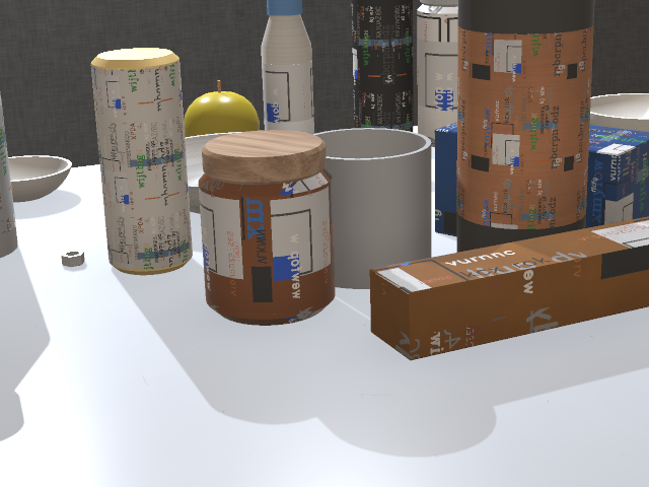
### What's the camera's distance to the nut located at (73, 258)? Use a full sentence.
The nut located at (73, 258) has a depth from the camera of 75.4 centimeters.

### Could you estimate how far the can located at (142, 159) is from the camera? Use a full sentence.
The can located at (142, 159) has a depth from the camera of 70.9 centimeters.

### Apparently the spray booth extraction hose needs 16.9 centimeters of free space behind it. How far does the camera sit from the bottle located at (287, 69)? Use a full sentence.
The depth at the bottle located at (287, 69) is 99.6 centimeters.

